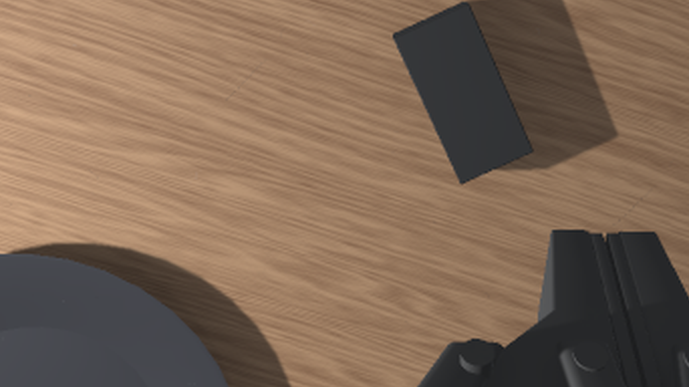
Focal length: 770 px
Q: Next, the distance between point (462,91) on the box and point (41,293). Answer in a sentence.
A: The 3D distance between point (462,91) on the box and point (41,293) comes to 263 millimetres.
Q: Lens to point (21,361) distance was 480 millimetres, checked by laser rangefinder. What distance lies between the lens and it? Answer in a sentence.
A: The depth of point (21,361) is 480 millimetres.
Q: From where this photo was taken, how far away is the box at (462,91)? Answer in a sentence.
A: The camera sees the box at (462,91) at a depth of 394 millimetres.
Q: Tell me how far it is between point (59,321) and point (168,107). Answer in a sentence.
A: The vector from point (59,321) to point (168,107) has a length of 141 millimetres.
